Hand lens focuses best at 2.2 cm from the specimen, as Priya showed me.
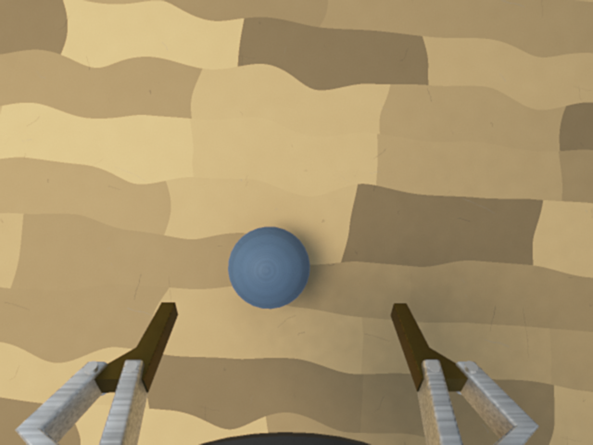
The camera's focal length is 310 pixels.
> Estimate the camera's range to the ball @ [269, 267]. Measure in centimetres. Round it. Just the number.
23
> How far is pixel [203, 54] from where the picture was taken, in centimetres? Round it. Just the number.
30
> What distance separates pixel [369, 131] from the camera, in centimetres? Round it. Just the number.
30
